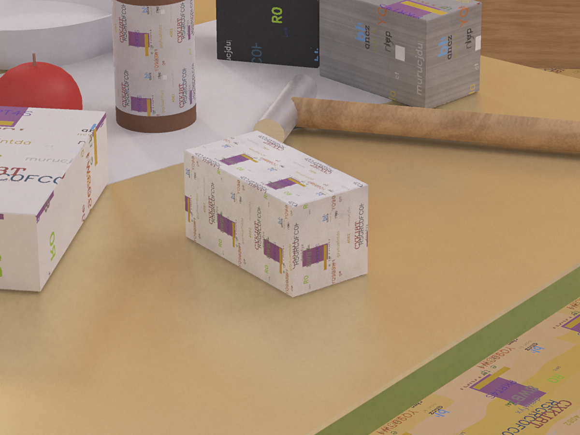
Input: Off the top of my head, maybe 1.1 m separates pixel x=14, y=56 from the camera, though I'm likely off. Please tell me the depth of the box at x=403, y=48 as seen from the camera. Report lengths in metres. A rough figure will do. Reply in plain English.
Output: Roughly 1.9 m from the viewpoint.
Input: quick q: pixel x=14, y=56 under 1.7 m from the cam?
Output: no
